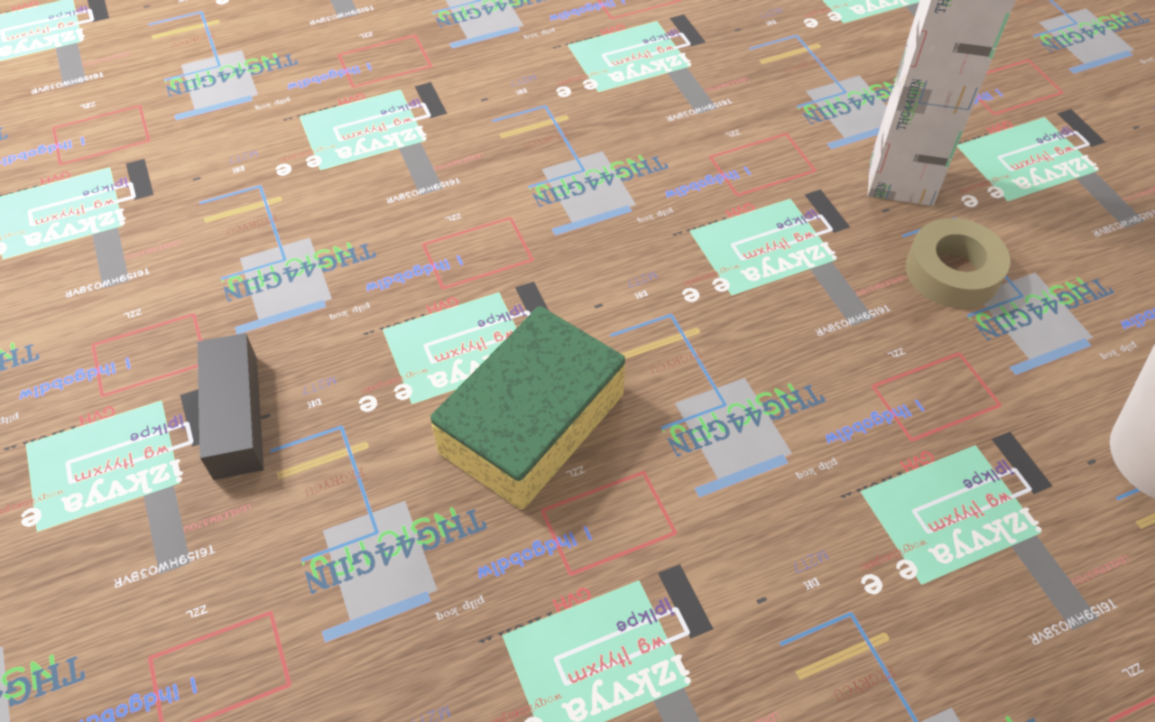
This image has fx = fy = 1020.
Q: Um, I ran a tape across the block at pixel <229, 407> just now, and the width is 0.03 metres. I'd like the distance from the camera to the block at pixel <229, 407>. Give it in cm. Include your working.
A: Real span ≈ 3.0 cm (your figure)
Endpoints: (198, 408), (258, 404)
Span in the image = √((258 - 198)² + (408 - 404)²) = 60 px
Distance = focal length × real span / span in the image = 1020 × 3.0 / 60 = 51.0 cm
